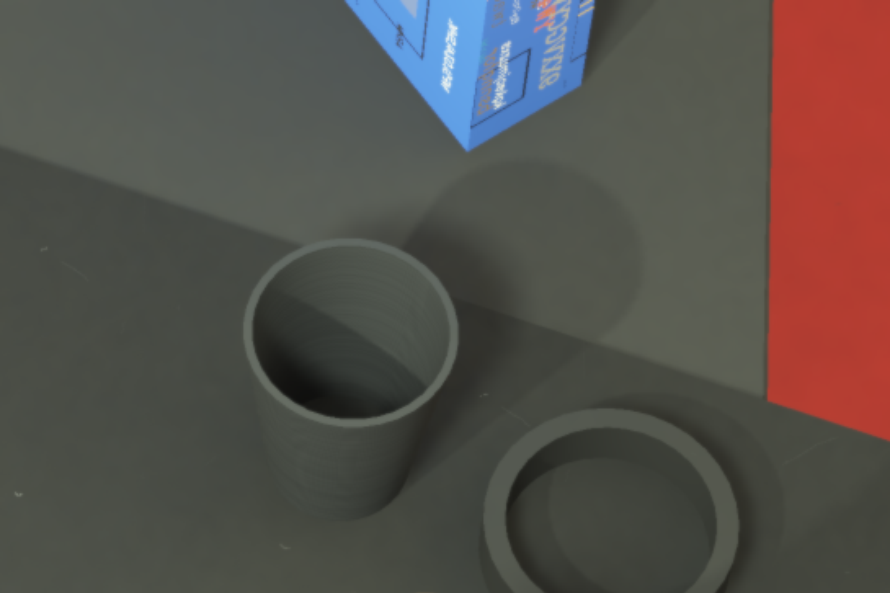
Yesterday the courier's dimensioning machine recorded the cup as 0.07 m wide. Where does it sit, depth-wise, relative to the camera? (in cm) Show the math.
Physical size ≈ 7.0 cm (your figure)
Opposite edges: (244, 338), (432, 413)
Size in the image = √((432 − 244)² + (413 − 338)²) = 202 px
Focal length ≈ 5510 px
Depth = focal length × physical size / size in the image = 5510 × 7.0 / 202 = 190.9 cm
